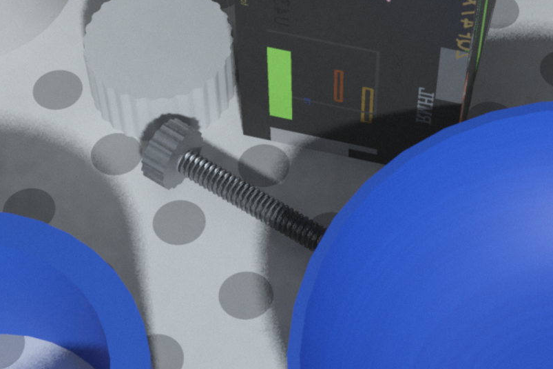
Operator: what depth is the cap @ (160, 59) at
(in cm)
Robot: 43.4 centimetres.
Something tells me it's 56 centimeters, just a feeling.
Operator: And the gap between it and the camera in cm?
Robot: 43.4 centimetres.
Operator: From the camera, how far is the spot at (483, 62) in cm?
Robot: 45.7 centimetres.
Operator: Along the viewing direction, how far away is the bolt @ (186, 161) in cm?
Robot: 42.4 centimetres.
